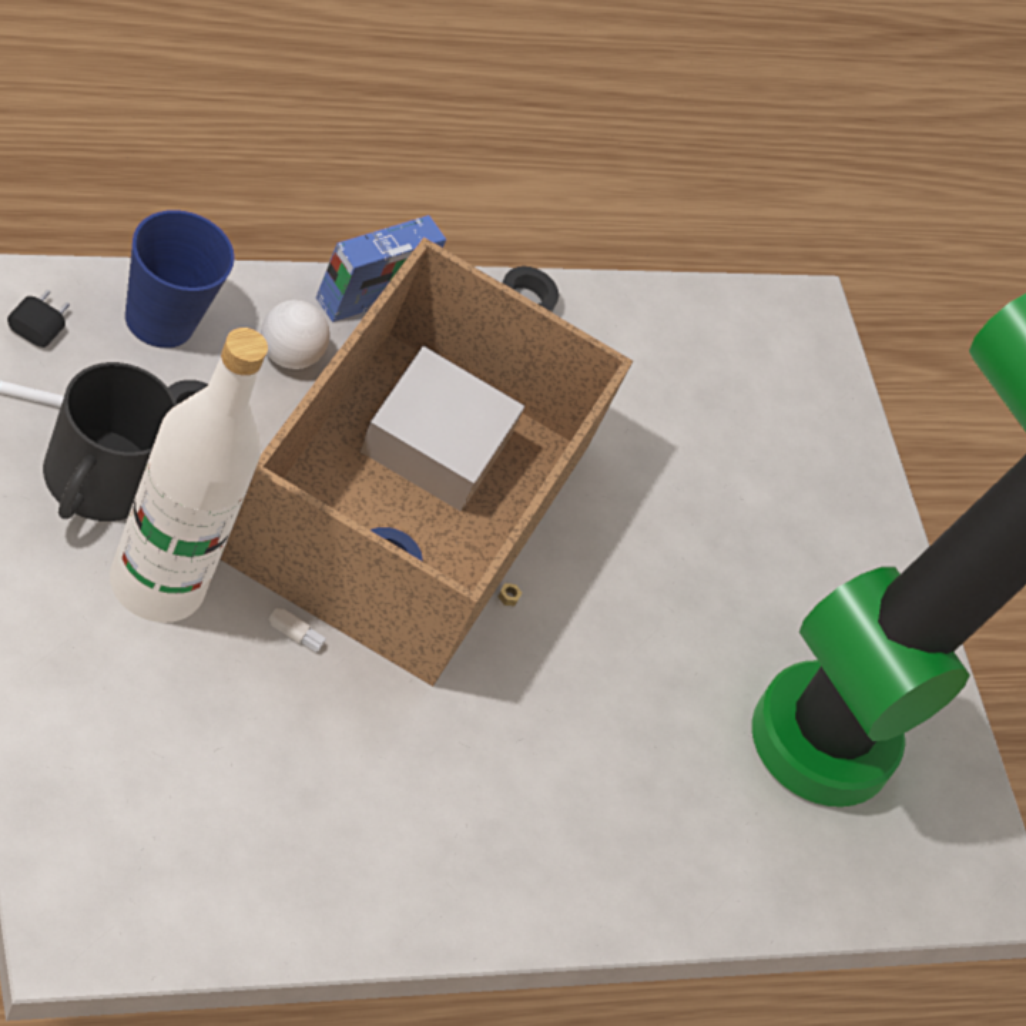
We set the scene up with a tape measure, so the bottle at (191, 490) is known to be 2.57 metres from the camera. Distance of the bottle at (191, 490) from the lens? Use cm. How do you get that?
Distance from the camera = 257.0 cm (your figure)
So the depth is 257.0 cm.
